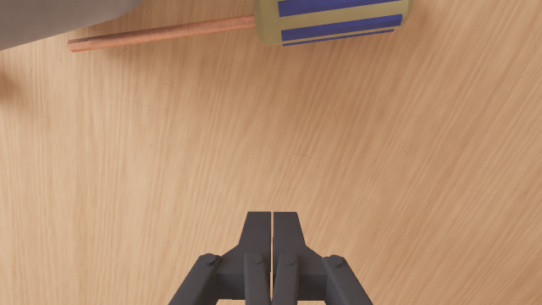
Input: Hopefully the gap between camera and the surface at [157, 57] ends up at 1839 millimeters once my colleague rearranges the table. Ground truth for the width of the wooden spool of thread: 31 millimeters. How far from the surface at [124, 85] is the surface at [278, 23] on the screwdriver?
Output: 86 millimeters.
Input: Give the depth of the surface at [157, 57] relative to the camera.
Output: 167 millimeters.
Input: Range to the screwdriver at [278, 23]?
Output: 138 millimeters.
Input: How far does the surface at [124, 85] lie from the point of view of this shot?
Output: 173 millimeters.
